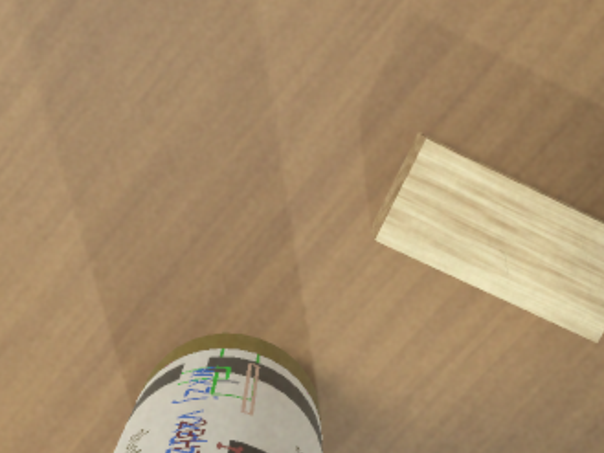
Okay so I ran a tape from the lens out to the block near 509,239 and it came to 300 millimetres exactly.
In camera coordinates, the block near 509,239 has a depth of 300 millimetres.
